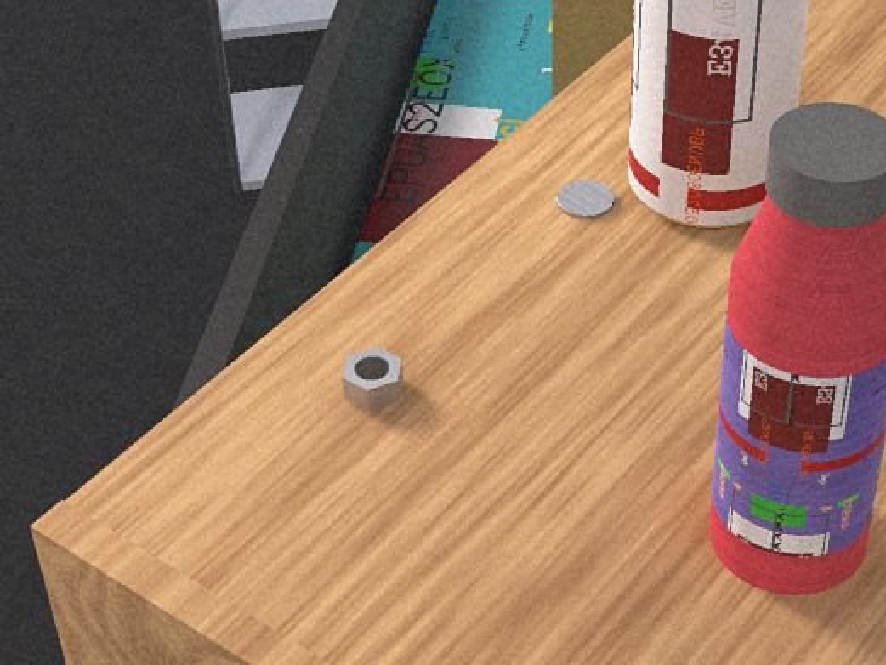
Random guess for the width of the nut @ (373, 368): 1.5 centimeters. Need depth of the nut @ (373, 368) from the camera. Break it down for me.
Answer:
Actual size ≈ 1.7 cm
Opposite edges: (342, 378), (402, 378)
Size in pixels = 402 − 342 = 60 px
Focal length ≈ 1900 px
Depth = focal length × actual size / size in pixels = 1900 × 1.7 / 60 = 53.8 cm
